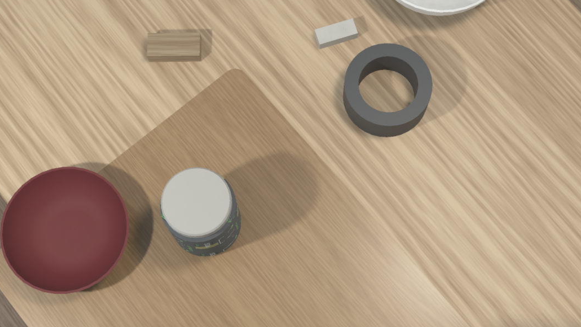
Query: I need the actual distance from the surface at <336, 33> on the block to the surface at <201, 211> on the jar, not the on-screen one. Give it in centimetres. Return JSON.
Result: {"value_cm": 32.9}
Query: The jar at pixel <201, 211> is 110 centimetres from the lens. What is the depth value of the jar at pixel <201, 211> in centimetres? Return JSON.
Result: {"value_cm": 110}
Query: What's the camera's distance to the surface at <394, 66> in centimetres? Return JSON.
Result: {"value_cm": 125.8}
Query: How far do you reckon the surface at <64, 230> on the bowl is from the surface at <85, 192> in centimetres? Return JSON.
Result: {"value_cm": 5.5}
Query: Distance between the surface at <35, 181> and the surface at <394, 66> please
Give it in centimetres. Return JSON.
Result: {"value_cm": 48.3}
